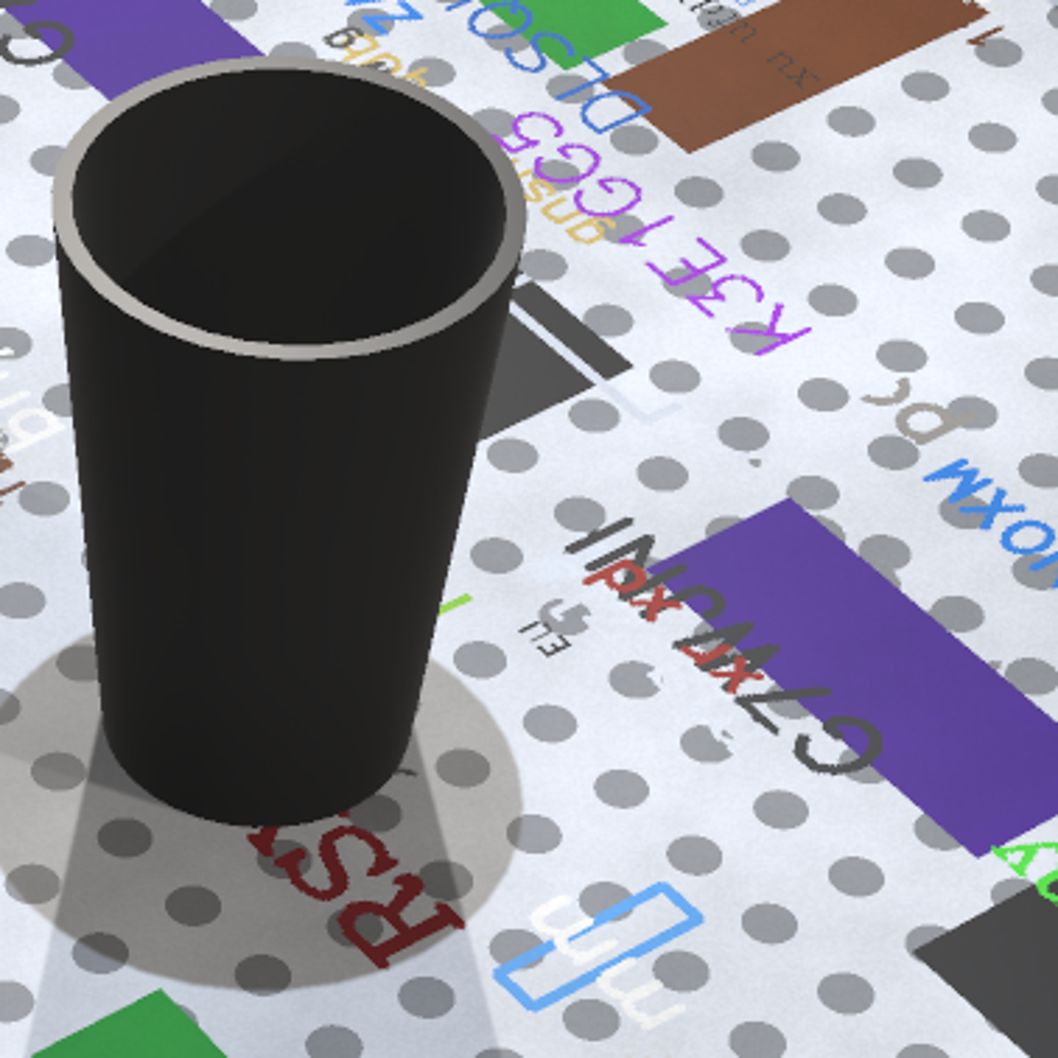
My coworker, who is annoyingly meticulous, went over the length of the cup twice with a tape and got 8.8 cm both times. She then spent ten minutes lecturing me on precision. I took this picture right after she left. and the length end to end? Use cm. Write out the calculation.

Physical span = 8.8 cm (your figure)
No estimate is needed, so the answer is 8.8 cm.
